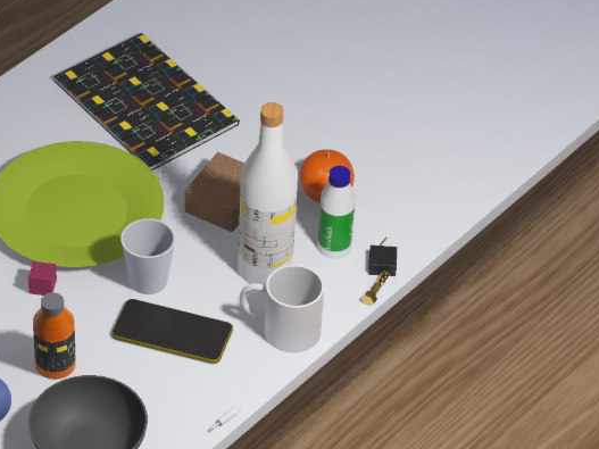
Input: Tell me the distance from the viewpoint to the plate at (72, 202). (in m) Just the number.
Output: 3.41
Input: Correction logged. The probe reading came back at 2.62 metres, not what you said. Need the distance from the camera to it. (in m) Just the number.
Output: 2.62
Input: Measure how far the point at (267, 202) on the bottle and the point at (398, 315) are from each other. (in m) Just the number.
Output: 0.73
